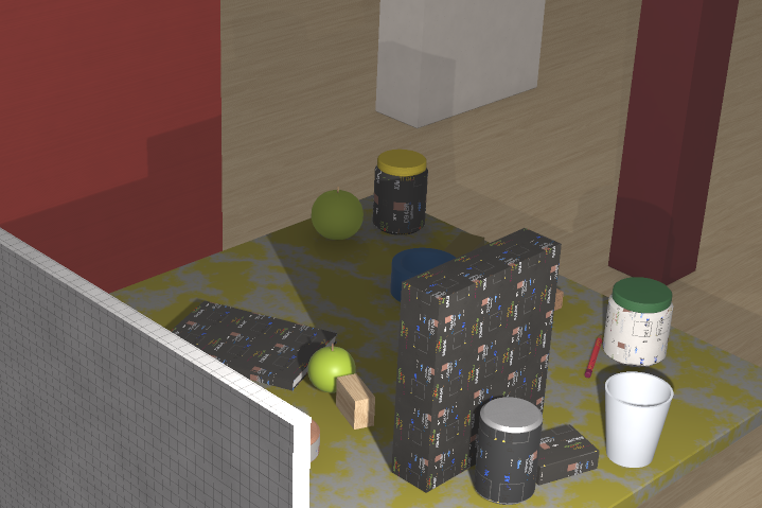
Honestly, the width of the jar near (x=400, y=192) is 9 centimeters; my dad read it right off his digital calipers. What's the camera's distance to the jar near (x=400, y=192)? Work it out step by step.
Physical span ~ 9.0 cm (your figure)
Edges: (374, 191), (426, 193)
Apparent span = sqrt((426 - 374)**2 + (193 - 191)**2) = 52 px
Focal length ~ 1520 px
Distance from the camera = focal length * physical span / apparent span = 1520 * 9.0 / 52 = 263.1 cm
